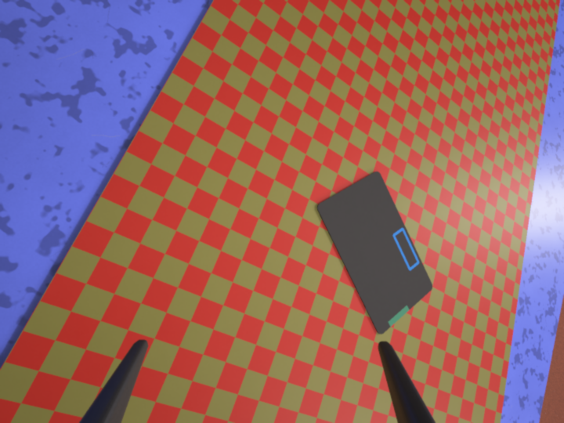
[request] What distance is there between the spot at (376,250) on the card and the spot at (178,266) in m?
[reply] 0.117 m
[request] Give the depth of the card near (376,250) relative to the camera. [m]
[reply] 0.21 m
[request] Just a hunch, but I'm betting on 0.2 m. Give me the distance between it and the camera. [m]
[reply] 0.21 m
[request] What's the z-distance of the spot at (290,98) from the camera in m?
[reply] 0.199 m
